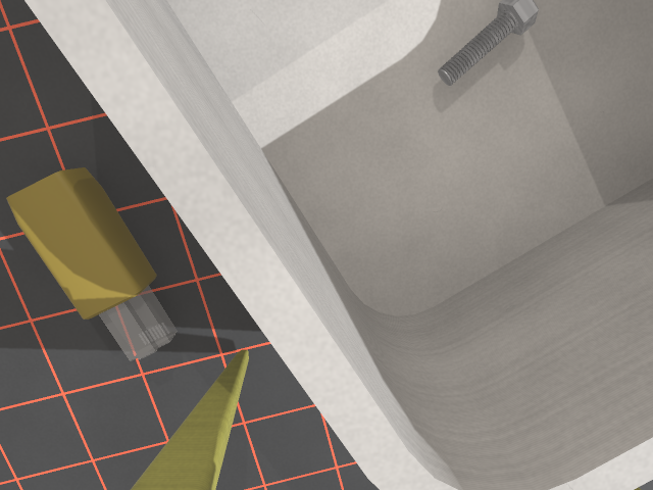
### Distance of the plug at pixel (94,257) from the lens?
~99 millimeters.

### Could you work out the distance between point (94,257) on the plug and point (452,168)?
~89 millimeters.

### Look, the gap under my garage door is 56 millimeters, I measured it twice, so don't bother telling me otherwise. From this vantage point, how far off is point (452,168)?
~111 millimeters.

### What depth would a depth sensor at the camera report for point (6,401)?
~121 millimeters.

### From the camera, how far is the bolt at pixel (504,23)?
~98 millimeters.

